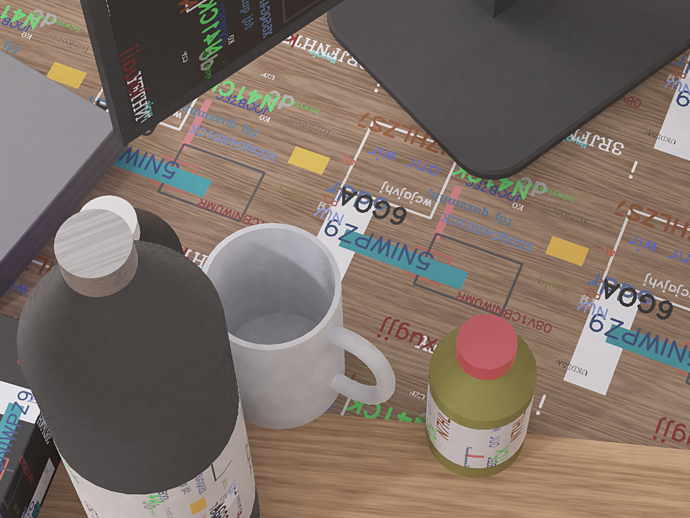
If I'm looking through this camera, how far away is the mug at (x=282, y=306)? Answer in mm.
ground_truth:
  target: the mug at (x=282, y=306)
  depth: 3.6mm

That 3.6mm doesn't fit this picture. I'd estimate 964mm.

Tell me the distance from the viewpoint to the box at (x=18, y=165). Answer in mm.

990mm

